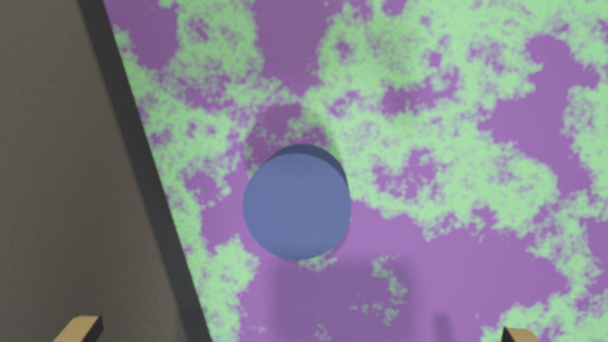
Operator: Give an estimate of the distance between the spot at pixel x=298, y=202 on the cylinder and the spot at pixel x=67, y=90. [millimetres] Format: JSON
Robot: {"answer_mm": 97}
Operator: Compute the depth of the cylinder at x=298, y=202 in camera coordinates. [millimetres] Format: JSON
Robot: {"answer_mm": 167}
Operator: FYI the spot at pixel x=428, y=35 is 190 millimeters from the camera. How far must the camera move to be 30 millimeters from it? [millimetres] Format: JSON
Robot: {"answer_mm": 160}
